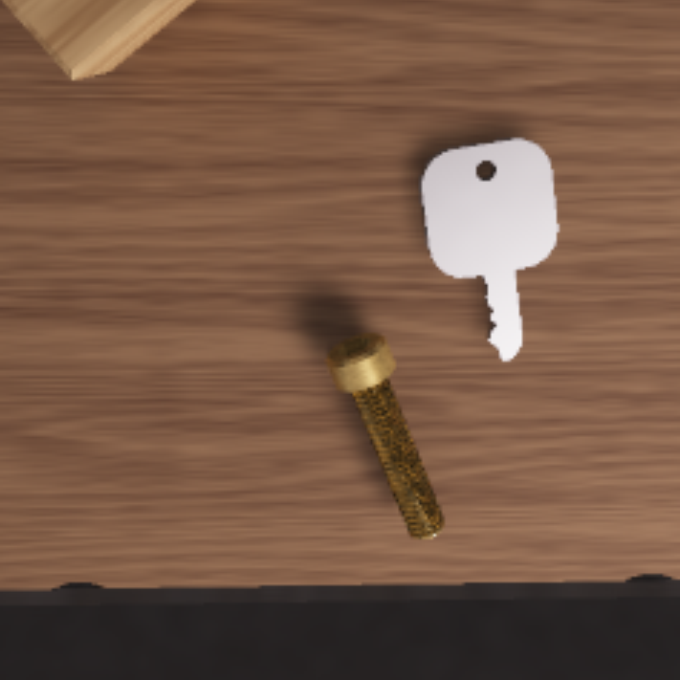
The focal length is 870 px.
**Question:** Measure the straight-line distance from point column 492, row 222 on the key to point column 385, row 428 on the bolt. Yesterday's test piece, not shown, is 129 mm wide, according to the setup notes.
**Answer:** I'd say 45 mm.

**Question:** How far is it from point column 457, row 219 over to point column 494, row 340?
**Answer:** ~26 mm

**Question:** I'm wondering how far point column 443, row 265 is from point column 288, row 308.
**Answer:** My estimate is 31 mm.

